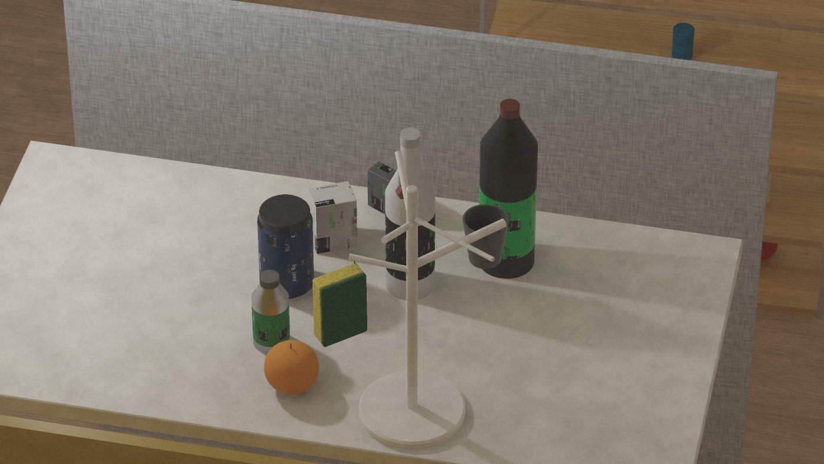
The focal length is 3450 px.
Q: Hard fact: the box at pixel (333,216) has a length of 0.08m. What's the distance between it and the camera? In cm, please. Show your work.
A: True span = 8.0 cm (as stated)
Edge pixels: (330, 184), (338, 249)
Span in pixels = sqrt((338 - 330)^2 + (249 - 184)^2) = 65 px
Distance = focal length * true span / span in pixels = 3450 * 8.0 / 65 = 424.6 cm
